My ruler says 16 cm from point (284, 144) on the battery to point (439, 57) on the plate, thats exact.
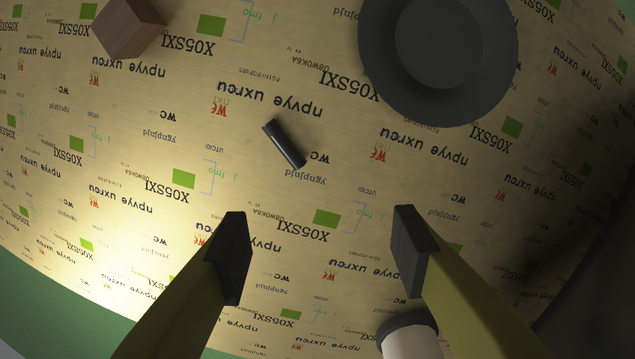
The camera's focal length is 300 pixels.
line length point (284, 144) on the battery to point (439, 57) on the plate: 16 cm.
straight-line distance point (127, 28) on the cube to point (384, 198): 28.6 cm.
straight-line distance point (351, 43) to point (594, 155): 34.4 cm.
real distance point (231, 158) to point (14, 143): 36 cm.
